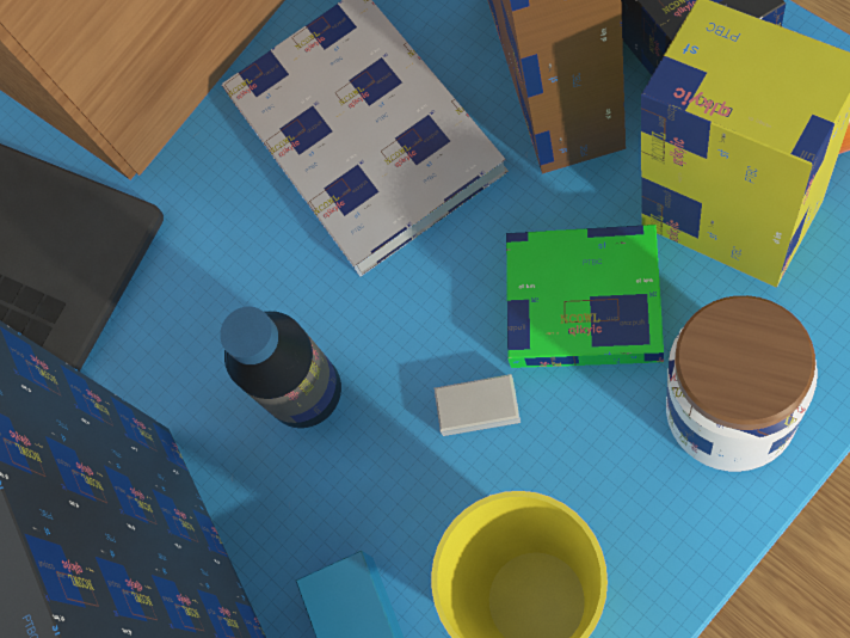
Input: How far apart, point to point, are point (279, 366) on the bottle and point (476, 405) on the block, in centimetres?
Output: 13 centimetres
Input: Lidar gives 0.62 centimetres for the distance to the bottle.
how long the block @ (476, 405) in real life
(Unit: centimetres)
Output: 4.9 centimetres
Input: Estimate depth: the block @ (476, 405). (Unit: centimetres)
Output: 71.4 centimetres
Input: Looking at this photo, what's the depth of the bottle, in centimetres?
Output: Roughly 66.1 centimetres. The 0.62 centimetres figure must have the wrong number or unit.
